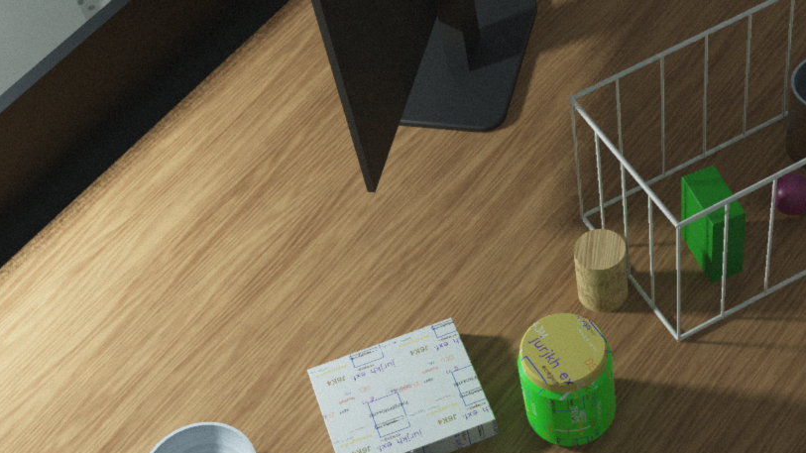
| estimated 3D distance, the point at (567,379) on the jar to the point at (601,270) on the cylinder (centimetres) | 15 |
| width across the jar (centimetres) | 8 |
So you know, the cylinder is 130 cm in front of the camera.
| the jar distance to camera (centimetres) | 119 |
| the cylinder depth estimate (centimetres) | 130 |
